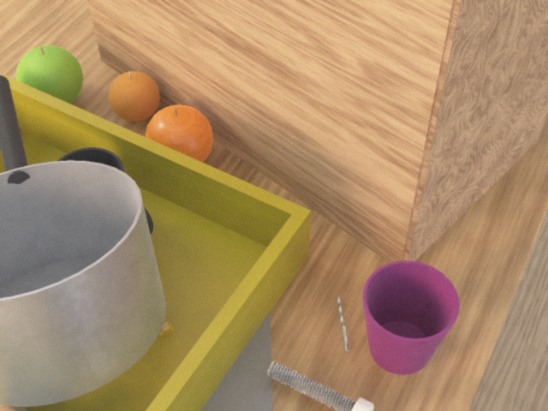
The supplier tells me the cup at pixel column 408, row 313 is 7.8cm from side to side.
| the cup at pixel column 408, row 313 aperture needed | 7.8cm |
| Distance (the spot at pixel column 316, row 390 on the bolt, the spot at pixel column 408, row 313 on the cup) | 11.9cm |
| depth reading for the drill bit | 74.7cm |
